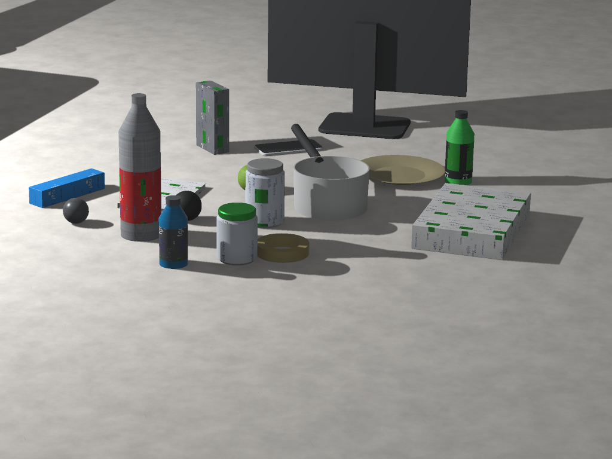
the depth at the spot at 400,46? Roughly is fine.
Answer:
4.5 meters.
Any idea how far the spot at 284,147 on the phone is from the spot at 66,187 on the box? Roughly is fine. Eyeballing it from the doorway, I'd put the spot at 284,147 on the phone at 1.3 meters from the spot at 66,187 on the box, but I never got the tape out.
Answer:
0.6 meters.
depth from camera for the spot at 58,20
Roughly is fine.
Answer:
5.7 meters.
